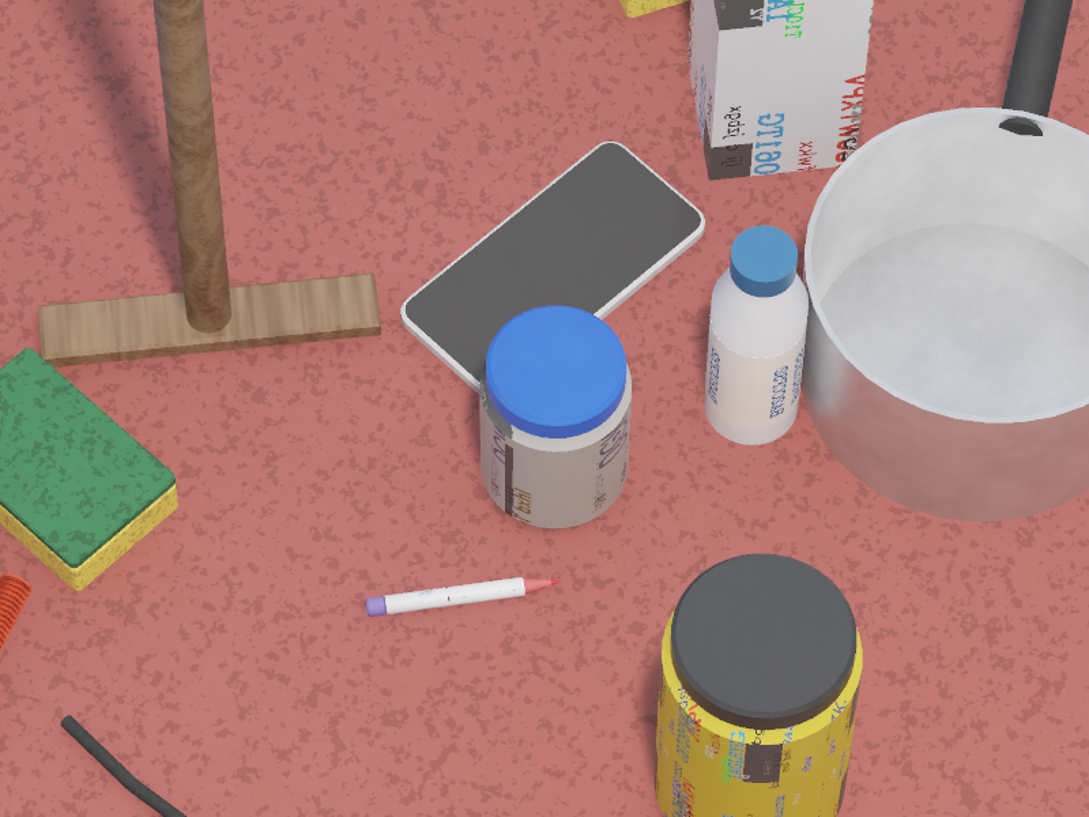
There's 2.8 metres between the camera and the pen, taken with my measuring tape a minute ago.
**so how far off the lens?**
Depth: 2.8 metres.

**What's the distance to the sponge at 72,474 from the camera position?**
It's 2.81 metres away.

